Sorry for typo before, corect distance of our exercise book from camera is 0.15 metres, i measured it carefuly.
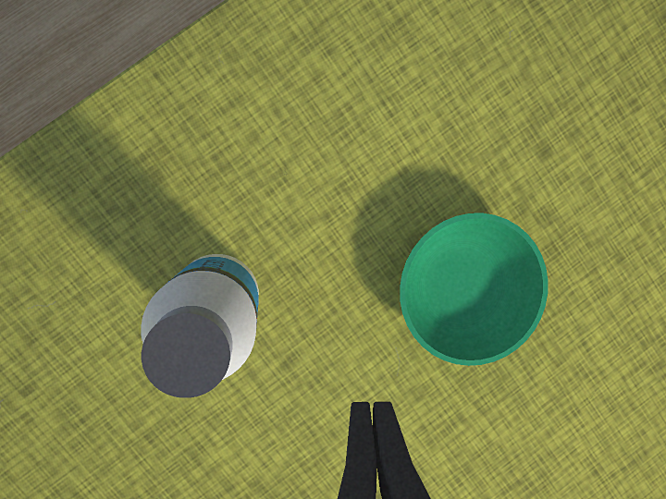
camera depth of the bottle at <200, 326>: 0.182 metres
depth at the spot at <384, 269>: 0.309 metres
